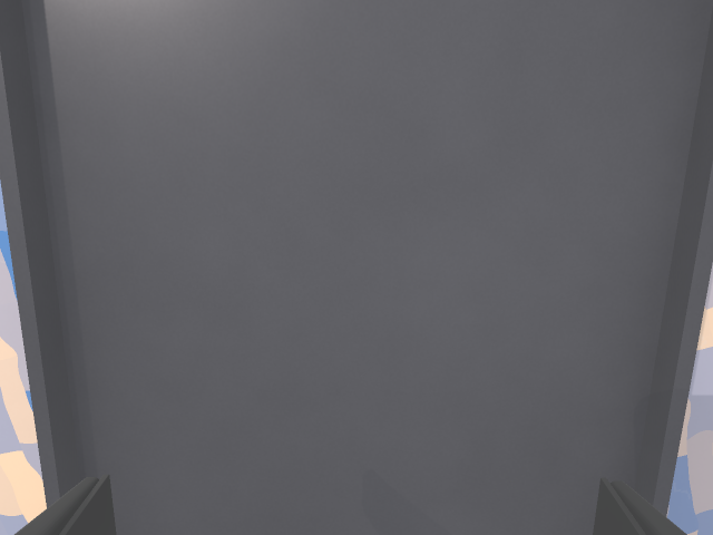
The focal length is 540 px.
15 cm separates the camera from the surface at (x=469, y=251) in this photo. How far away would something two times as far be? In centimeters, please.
30 cm.
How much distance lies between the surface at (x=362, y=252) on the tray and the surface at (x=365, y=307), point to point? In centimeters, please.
1.6 cm.
